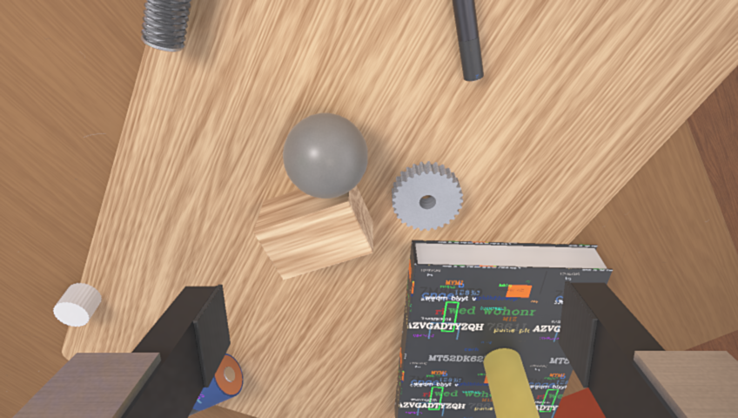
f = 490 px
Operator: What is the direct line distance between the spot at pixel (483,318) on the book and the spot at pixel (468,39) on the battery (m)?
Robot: ~0.178 m
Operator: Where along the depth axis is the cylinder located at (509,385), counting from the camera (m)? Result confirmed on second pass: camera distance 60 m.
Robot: It looks closer to 0.315 m, so I'd double-check that 60 m.
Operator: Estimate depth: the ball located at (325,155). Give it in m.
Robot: ~0.239 m
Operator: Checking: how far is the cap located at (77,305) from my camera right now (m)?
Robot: ~0.326 m
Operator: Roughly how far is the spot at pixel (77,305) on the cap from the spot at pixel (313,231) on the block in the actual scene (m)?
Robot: ~0.178 m
